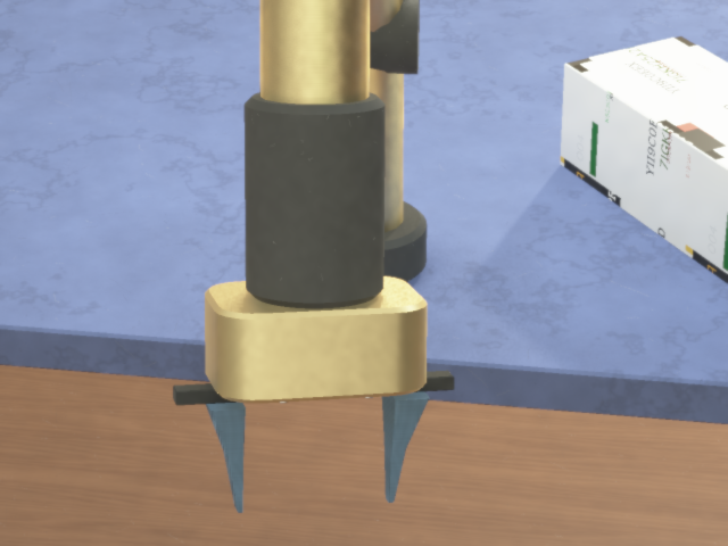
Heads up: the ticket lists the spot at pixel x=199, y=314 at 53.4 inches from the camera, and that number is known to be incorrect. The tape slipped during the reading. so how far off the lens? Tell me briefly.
Looks like 54.3 inches.
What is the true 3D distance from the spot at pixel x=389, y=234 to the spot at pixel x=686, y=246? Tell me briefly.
About 7.9 inches apart.
